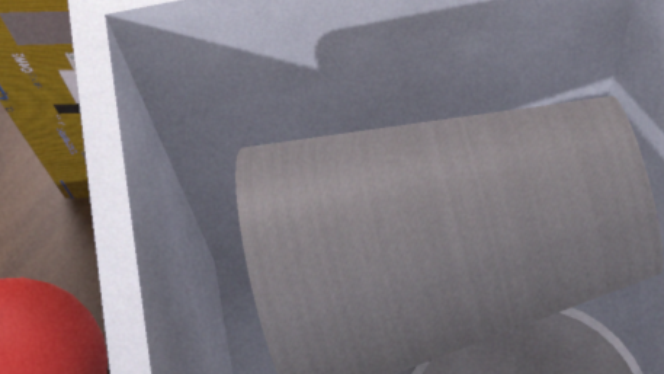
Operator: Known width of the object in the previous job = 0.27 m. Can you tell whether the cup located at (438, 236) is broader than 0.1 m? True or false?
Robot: False
